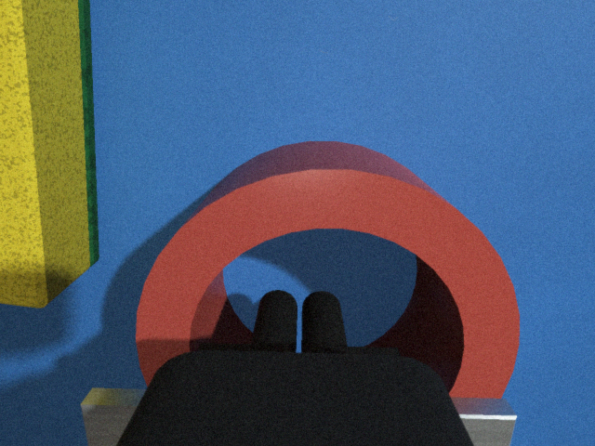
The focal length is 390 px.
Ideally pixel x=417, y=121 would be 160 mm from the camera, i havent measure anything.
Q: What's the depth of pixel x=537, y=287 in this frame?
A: 155 mm
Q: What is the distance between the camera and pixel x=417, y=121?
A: 135 mm
